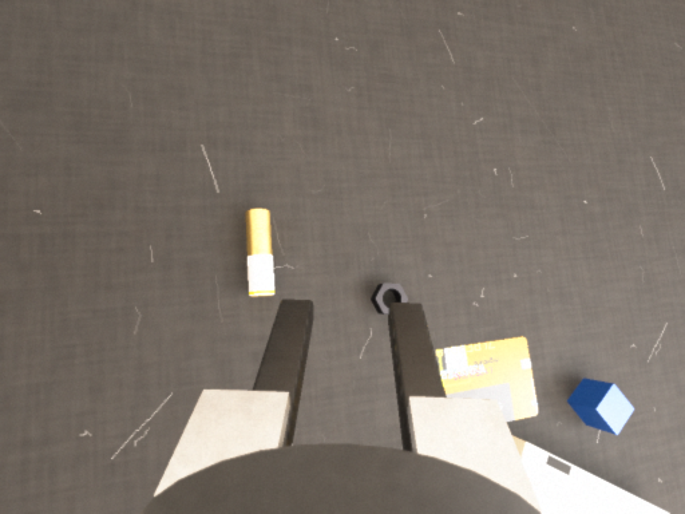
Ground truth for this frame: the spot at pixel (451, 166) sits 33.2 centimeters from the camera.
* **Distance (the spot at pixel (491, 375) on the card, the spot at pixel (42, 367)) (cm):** 32.4
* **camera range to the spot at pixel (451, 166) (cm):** 33.2
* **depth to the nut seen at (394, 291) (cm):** 29.4
